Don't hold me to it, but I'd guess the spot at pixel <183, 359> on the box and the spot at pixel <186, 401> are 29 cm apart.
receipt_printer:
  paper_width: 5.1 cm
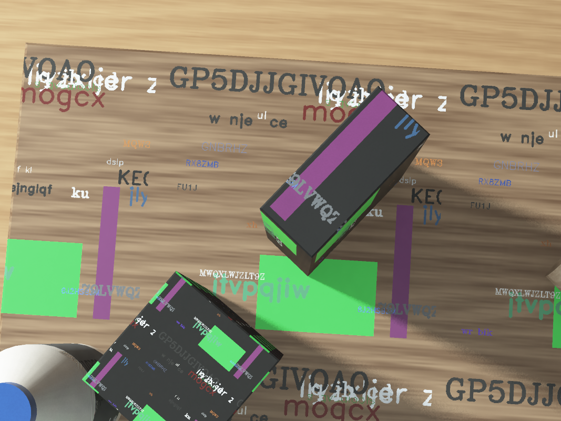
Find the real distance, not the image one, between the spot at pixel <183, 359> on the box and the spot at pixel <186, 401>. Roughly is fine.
It's about 2 cm.
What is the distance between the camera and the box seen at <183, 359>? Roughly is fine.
It's roughly 56 cm from the lens.
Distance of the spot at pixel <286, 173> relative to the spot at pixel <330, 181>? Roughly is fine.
About 18 cm.
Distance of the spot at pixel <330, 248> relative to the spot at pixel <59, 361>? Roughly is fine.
About 18 cm, straight-line.
